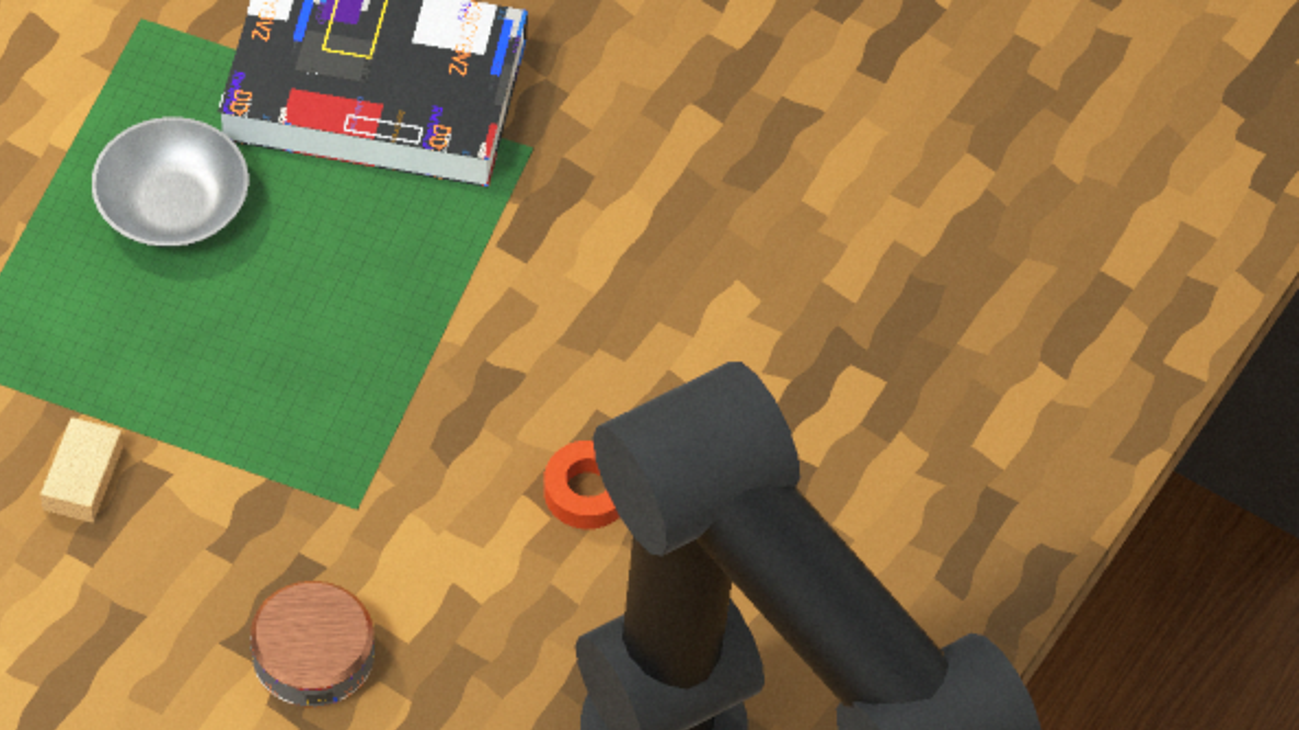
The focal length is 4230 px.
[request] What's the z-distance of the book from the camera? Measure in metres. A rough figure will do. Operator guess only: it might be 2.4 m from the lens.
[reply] 3.1 m
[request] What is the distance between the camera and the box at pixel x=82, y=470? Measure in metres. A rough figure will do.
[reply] 3 m
